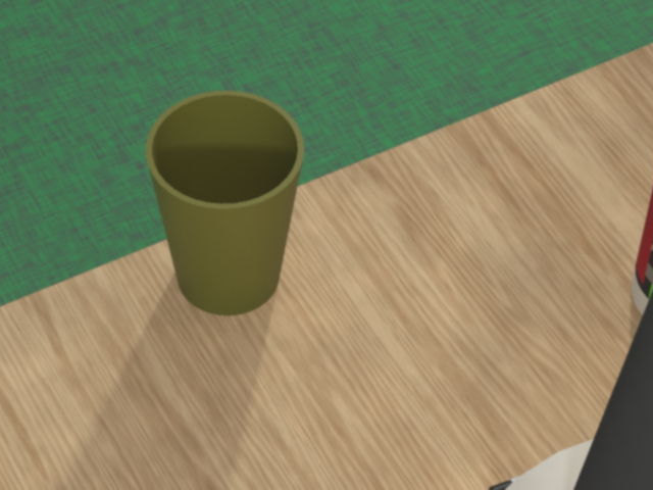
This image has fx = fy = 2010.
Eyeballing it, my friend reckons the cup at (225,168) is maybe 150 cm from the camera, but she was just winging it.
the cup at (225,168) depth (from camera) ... 102.3 cm
